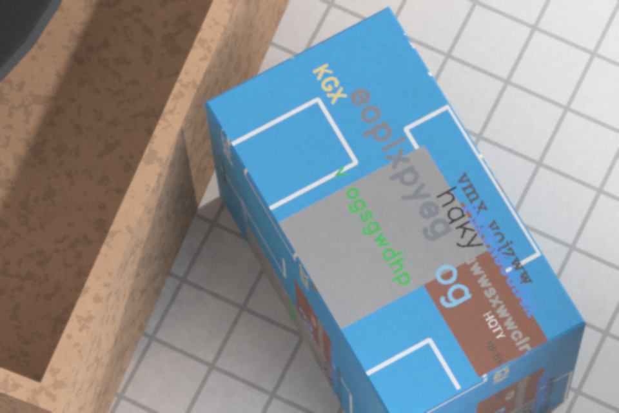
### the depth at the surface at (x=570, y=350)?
77.7 cm

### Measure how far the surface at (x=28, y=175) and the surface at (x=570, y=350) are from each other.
19.4 cm

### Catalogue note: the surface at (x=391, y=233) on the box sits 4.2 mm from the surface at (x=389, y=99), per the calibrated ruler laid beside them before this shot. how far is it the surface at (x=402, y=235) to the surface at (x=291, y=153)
4.1 cm

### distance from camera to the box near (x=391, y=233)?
76.7 cm

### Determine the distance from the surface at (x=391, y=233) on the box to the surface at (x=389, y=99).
Roughly 4.2 cm. The 4.2 mm figure must have the wrong number or unit.

